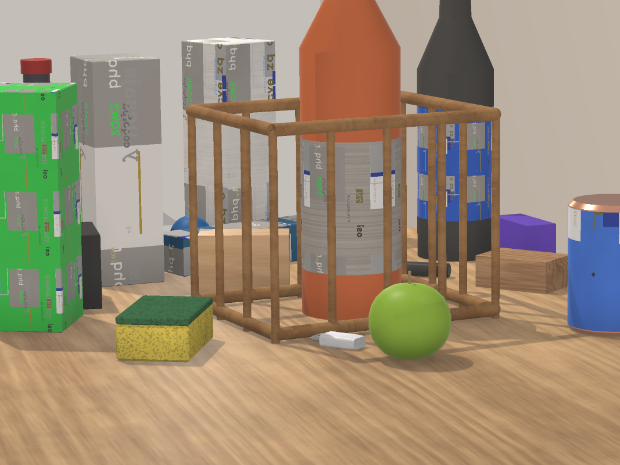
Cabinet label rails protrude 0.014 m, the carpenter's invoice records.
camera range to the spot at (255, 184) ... 2.33 m
